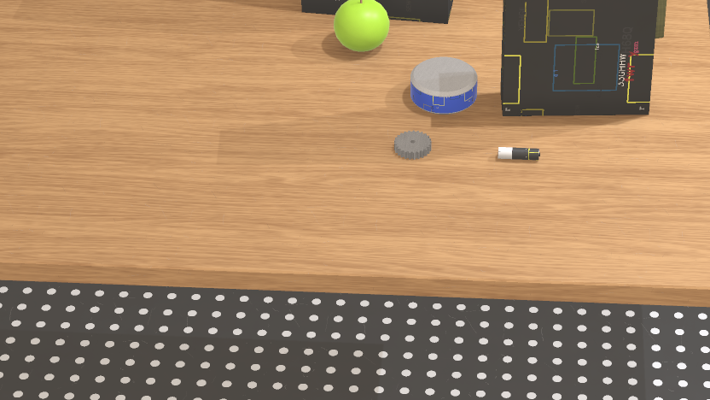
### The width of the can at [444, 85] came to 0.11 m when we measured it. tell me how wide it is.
0.11 m

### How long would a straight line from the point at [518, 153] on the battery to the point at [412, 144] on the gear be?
0.17 m

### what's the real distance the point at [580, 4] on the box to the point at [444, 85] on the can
0.28 m

